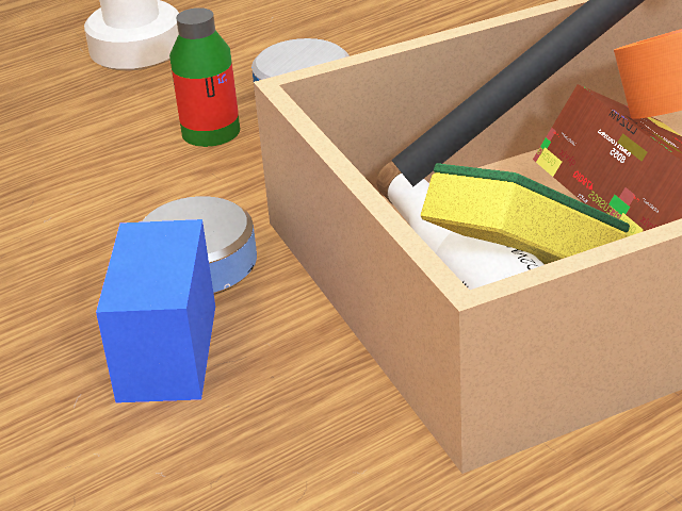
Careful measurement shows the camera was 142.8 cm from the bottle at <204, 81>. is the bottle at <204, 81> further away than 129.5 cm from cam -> yes
